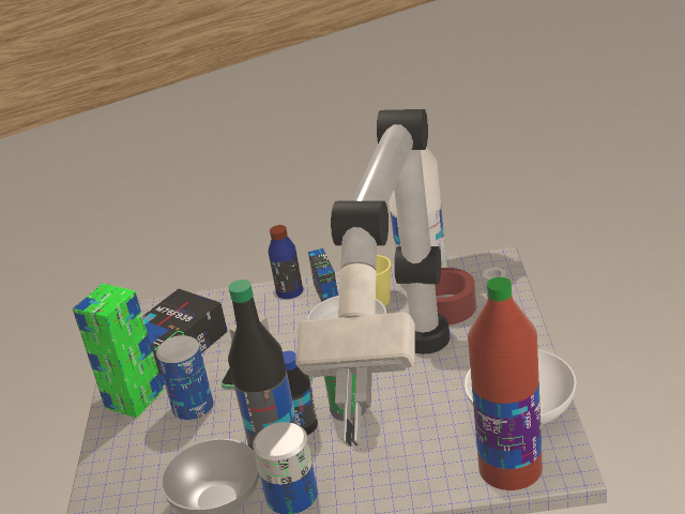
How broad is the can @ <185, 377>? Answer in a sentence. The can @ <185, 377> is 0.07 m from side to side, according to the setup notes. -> The width across the can @ <185, 377> works out to 0.07 m.
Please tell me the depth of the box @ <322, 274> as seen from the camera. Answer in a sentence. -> Relative to the camera, the box @ <322, 274> sits at a depth of 2.02 m.
